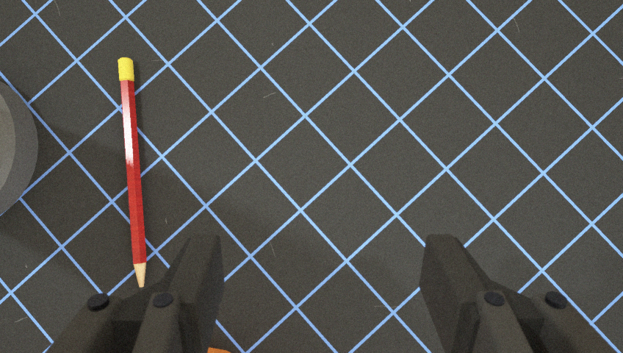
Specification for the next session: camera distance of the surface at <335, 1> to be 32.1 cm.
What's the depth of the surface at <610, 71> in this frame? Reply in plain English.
Measured from the camera, the surface at <610, 71> is 22.4 cm away.
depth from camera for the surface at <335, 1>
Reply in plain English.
The camera sees the surface at <335, 1> at a depth of 22.9 cm.
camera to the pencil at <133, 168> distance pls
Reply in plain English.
The camera sees the pencil at <133, 168> at a depth of 21.9 cm.
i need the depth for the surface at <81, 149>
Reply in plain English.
The range from the camera to the surface at <81, 149> is 22.7 cm.
